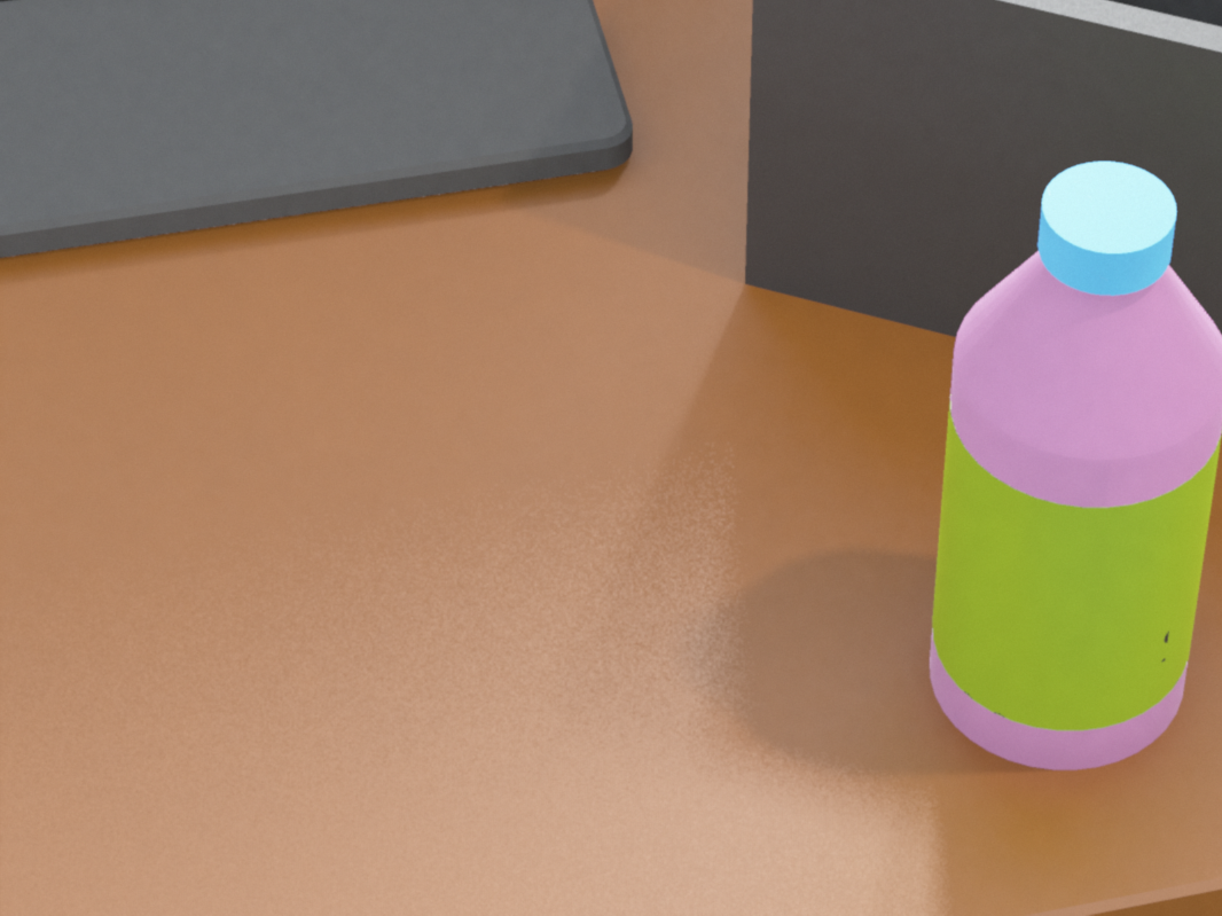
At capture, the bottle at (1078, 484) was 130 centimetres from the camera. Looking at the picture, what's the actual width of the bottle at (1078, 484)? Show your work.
Depth ≈ 130.0 cm (given)
Edges: (945, 447), (1213, 483)
Apparent size = √((1213 − 945)² + (483 − 447)²) = 270 px
Focal length ≈ 4200 px
Actual size = depth × apparent size / focal length = 130.0 × 270 / 4200 = 8.4 cm
